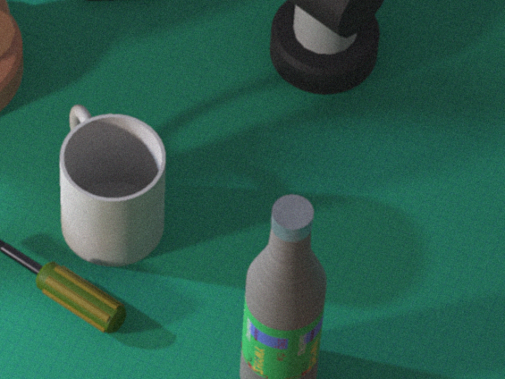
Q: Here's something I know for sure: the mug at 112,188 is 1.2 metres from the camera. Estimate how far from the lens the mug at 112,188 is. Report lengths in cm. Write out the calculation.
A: Depth = 120.0 cm (given)
Answer: 120.0 cm
